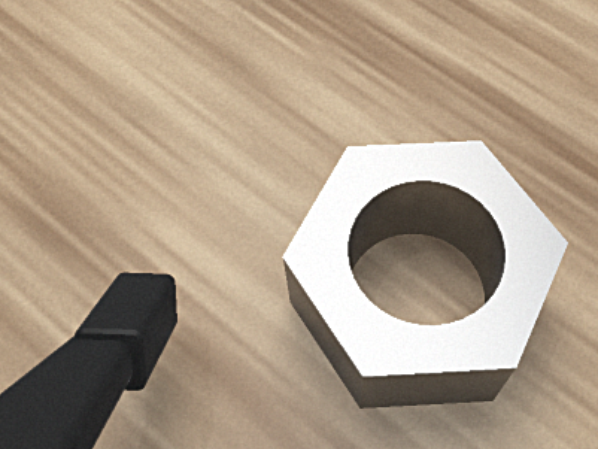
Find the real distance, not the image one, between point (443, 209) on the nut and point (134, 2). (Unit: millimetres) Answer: 84 millimeters
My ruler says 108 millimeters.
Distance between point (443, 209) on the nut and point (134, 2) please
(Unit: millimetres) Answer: 108 millimeters
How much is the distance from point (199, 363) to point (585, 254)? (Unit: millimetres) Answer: 92 millimeters
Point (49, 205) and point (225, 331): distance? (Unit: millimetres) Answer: 55 millimeters
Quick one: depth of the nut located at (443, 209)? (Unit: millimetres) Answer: 177 millimeters
